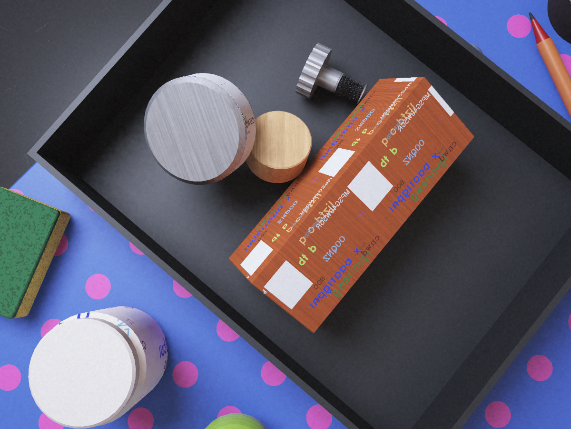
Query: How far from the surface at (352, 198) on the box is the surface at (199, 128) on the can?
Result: My estimate is 129 mm.
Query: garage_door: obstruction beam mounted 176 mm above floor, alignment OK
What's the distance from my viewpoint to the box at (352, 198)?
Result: 445 mm from the camera.
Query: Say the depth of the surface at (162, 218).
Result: About 529 mm.
